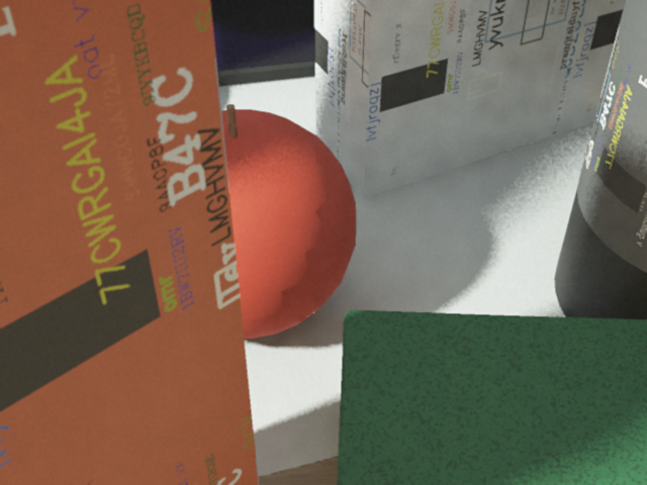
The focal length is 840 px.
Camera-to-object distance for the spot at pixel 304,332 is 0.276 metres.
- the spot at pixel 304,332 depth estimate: 0.276 metres.
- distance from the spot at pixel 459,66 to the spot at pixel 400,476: 0.165 metres.
